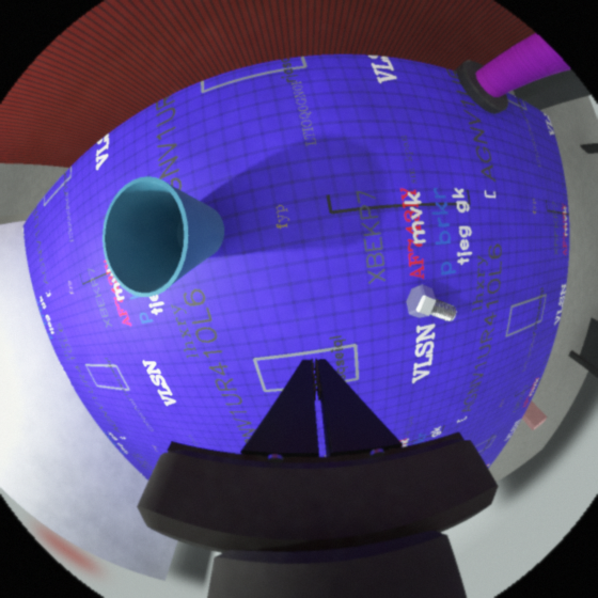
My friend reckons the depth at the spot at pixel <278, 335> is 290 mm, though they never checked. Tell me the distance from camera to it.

252 mm.

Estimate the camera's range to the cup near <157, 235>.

183 mm.

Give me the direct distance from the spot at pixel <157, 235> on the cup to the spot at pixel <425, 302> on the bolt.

280 mm.

